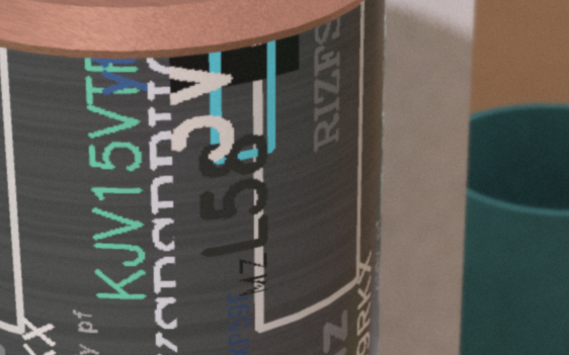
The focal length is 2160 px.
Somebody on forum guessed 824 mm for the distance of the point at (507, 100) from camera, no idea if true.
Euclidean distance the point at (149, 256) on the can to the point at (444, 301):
184 mm
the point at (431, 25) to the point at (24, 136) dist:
164 mm
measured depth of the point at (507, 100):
805 mm
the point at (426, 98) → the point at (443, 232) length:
31 mm
